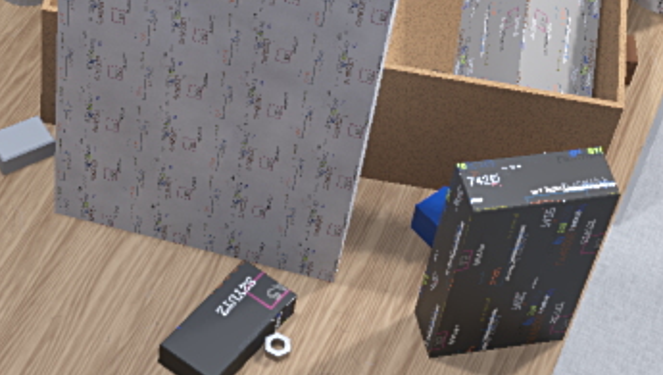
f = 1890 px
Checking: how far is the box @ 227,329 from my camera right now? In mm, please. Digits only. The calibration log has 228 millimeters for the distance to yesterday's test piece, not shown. 1254
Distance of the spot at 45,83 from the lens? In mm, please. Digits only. 1338
